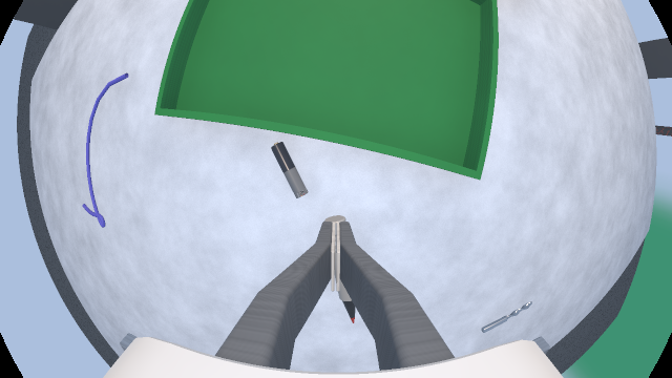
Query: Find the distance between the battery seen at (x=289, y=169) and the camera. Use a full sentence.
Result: The battery seen at (x=289, y=169) sits 16.5 centimetres from the camera.
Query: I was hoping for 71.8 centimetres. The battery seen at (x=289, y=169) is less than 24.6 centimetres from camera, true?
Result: yes
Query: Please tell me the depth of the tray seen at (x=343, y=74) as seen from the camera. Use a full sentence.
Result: The distance between the lens and the tray seen at (x=343, y=74) is 15.8 centimetres.
